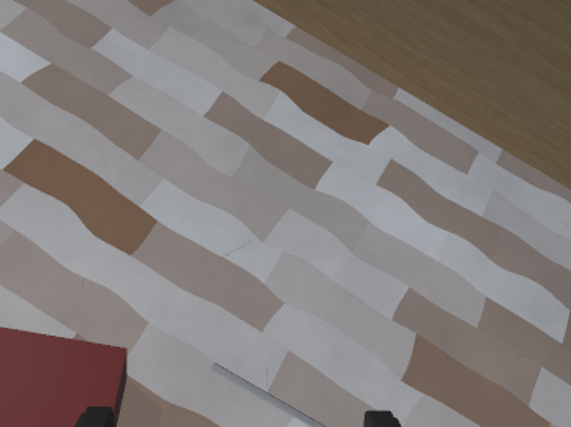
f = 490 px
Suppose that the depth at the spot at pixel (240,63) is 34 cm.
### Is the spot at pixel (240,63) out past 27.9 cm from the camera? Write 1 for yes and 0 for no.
1

